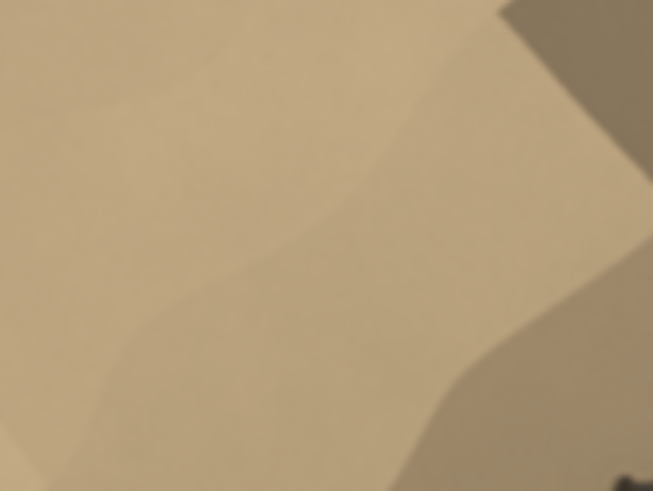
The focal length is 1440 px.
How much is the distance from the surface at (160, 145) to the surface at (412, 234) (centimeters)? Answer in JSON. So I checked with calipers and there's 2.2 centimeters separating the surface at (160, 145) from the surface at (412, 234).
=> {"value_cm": 2.2}
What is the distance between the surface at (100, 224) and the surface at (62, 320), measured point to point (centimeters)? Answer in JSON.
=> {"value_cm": 0.9}
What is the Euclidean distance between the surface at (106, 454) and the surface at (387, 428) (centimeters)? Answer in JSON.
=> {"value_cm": 2.4}
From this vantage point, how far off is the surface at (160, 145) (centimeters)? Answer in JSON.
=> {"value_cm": 11.7}
